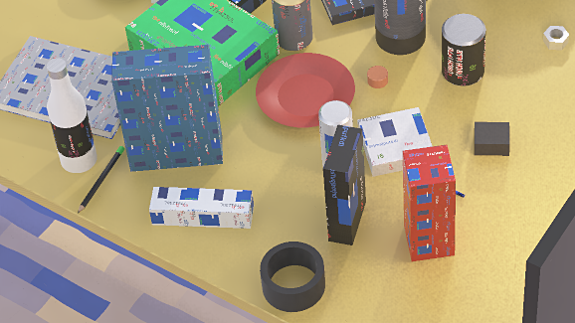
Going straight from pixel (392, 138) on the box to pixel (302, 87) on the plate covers 0.21 meters.
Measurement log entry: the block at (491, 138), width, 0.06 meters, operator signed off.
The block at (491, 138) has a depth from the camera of 2.93 meters.
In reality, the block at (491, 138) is 0.06 meters wide.
